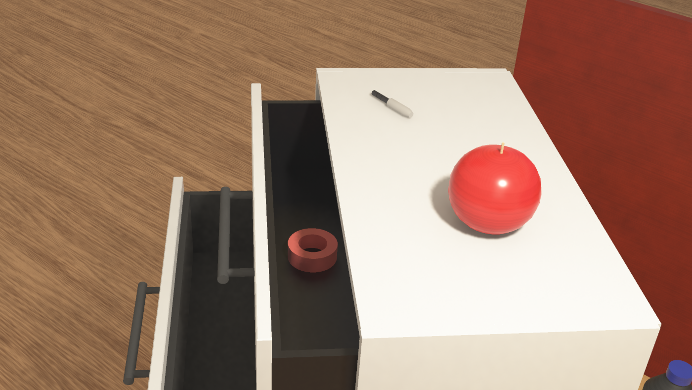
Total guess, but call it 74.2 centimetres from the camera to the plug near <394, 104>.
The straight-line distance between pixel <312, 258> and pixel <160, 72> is 286.9 centimetres.
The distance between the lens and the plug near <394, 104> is 93.4 centimetres.
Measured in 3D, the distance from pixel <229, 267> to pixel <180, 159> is 197.5 centimetres.
